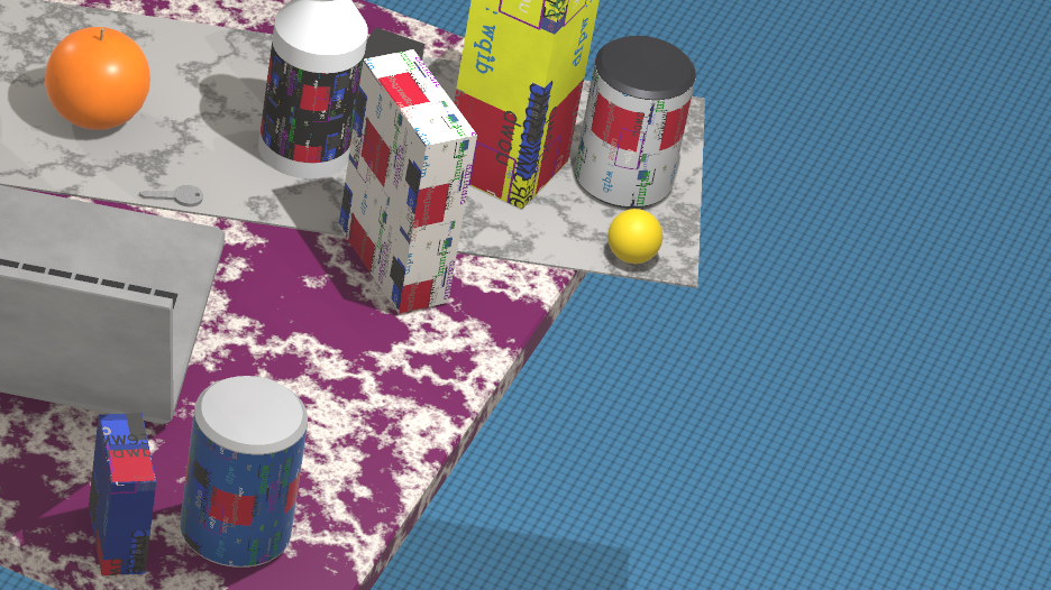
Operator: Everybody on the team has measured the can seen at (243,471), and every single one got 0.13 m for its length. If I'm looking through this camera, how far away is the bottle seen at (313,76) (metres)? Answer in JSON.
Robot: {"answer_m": 3.15}
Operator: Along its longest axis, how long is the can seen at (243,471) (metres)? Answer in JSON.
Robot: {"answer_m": 0.13}
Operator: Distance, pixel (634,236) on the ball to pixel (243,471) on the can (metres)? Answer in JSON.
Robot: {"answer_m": 0.46}
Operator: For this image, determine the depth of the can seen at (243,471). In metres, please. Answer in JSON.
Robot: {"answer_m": 2.81}
